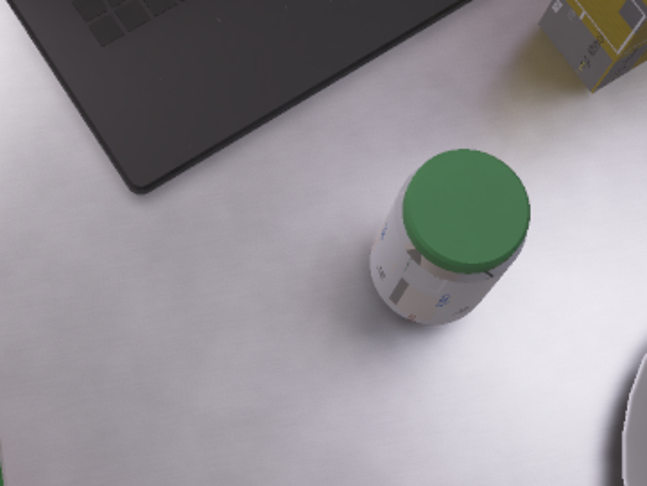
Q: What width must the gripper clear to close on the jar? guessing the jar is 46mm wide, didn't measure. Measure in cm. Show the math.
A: Distance ≈ 81.9 cm
Endpoints: (398, 194), (499, 278)
Size in pixels = √((499 - 398)² + (278 - 194)²) = 131 px
Focal length ≈ 1580 px
True size = distance · size in pixels / focal length = 81.9 · 131 / 1580 = 6.8 cm
